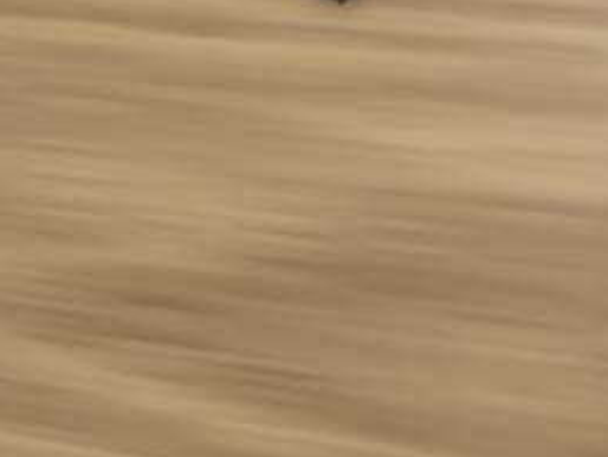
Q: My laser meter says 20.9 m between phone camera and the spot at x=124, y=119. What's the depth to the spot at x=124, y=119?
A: About 20.9 cm, going by the photo. Is 20.9 m a typo?
